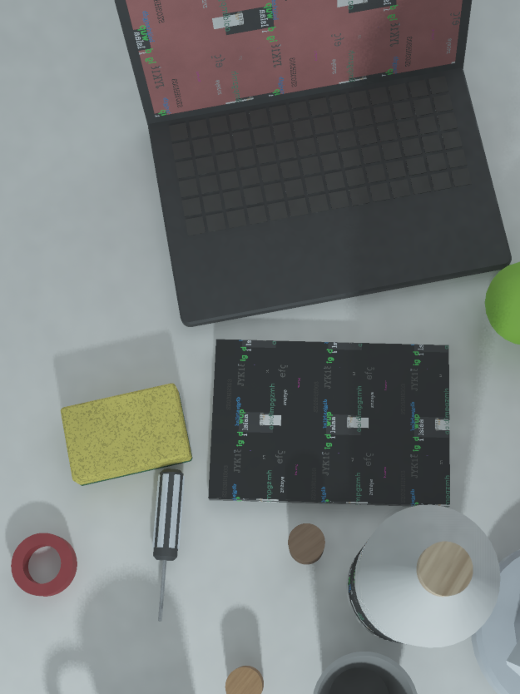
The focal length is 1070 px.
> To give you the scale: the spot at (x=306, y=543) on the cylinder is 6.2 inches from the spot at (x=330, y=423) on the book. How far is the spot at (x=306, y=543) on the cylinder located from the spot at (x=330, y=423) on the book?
6.2 inches, as you mentioned.
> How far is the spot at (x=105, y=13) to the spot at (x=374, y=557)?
Straight line: 34.4 inches.
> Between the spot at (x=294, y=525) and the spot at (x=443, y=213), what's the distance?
It comes to 16.8 inches.
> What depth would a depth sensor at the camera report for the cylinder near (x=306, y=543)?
It's 46.5 inches away.
